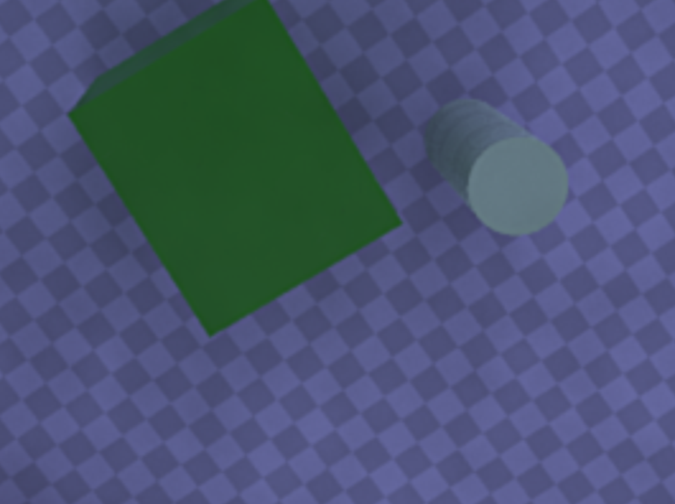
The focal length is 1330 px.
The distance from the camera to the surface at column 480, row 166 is 338 mm.
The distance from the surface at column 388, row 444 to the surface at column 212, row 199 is 136 mm.
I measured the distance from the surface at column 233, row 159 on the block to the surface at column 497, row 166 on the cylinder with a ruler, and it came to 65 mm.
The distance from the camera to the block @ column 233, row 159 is 317 mm.
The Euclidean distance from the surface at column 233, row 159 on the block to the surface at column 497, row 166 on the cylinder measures 65 mm.
